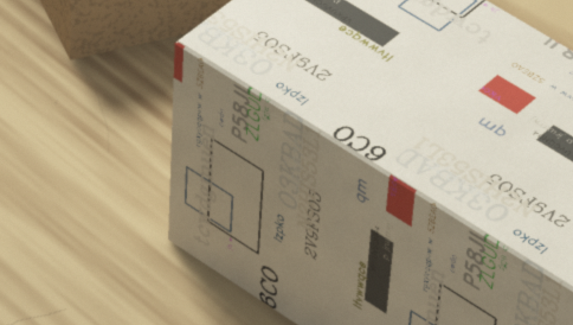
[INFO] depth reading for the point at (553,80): 86 centimetres.
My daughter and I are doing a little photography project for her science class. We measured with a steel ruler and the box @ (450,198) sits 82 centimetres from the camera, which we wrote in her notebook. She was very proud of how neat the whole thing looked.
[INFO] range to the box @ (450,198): 82 centimetres.
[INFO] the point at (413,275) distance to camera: 84 centimetres.
